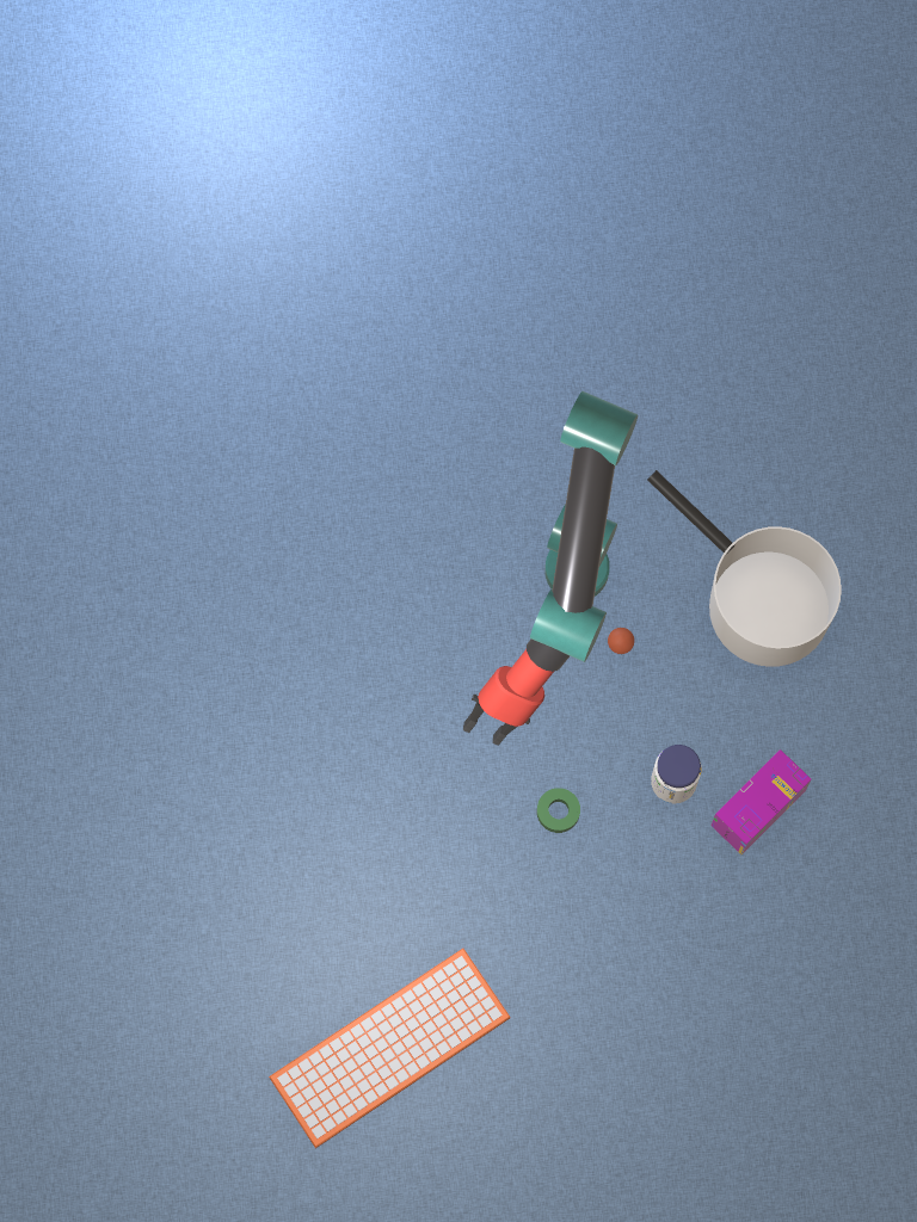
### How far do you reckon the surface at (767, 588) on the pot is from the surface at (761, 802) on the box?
Close to 0.38m.

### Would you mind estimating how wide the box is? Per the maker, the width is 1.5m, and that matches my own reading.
That 1.5m doesn't fit this picture. I'd estimate 0.07m.

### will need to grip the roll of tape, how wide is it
Looks like 0.07m.

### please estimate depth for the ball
It's roughly 4.97m from the lens.

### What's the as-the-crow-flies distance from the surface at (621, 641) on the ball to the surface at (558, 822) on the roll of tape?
It comes to 0.31m.

